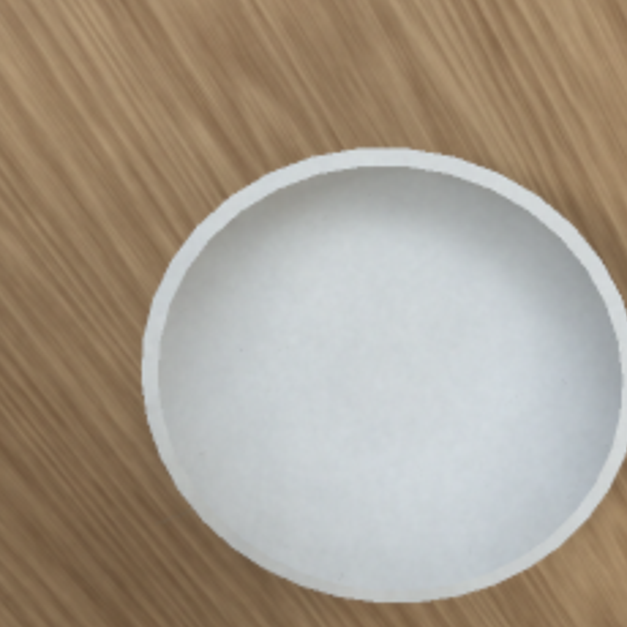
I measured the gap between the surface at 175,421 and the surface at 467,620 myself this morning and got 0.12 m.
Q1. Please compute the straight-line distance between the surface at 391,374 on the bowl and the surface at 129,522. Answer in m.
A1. 0.096

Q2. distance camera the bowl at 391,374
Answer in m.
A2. 0.327

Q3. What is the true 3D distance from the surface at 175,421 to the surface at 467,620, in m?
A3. 0.12

